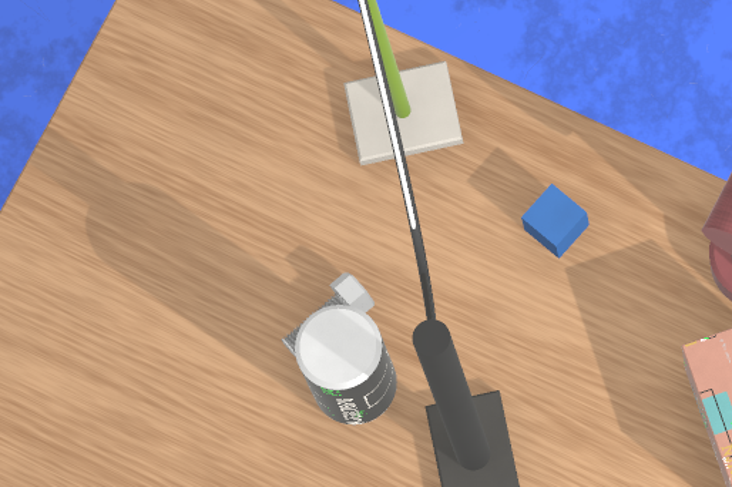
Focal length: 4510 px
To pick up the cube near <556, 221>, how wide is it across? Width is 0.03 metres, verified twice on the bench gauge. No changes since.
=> For the cube near <556, 221>, the width is 0.03 metres.
